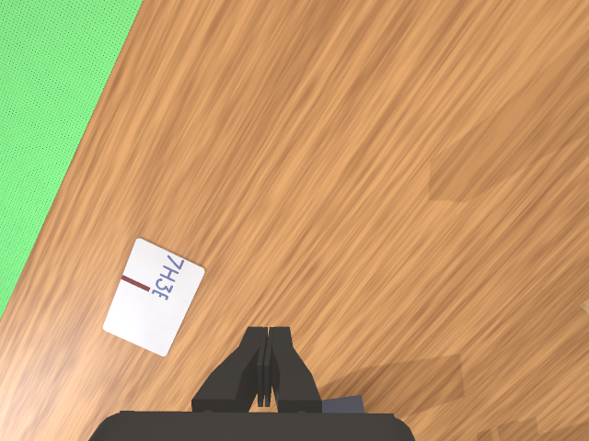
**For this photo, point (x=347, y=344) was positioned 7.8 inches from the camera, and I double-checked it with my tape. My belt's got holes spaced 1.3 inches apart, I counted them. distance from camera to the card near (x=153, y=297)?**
about 7.7 inches

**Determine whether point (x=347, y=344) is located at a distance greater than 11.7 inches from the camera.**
no

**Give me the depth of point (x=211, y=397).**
about 3.9 inches

